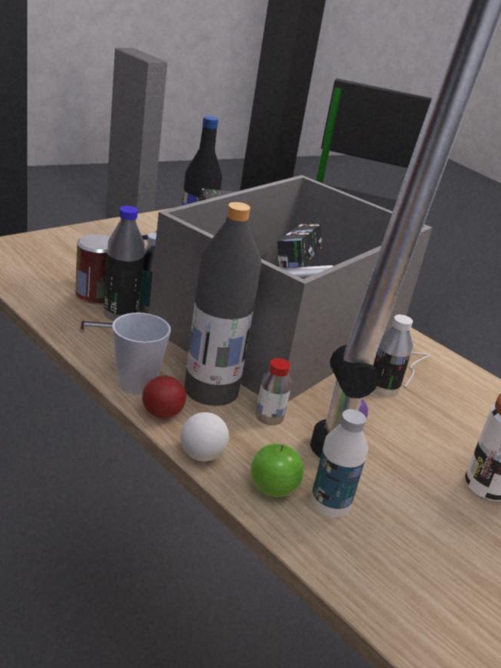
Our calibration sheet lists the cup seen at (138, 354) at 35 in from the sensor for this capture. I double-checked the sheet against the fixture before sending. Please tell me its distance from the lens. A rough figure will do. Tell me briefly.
35 in.
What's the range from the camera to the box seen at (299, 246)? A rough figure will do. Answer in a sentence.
That's 39 in.
